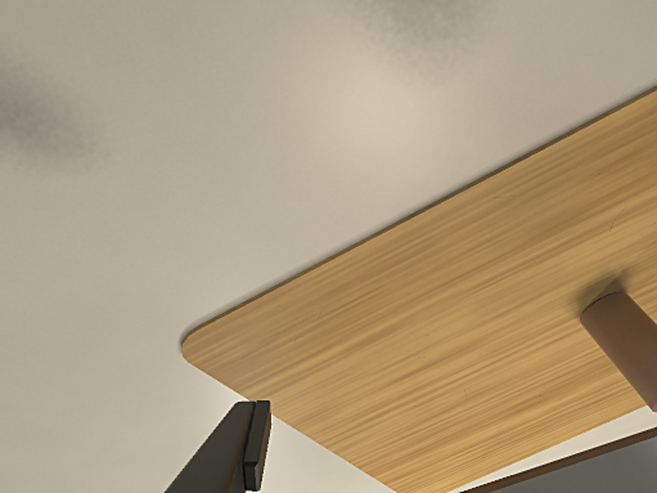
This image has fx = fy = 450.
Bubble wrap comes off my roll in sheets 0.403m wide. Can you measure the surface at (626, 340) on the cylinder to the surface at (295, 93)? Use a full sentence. Between the surface at (626, 340) on the cylinder and the surface at (295, 93), the distance is 0.177m.
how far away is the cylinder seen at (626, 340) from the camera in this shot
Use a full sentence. The distance from the camera to the cylinder seen at (626, 340) is 0.189m.
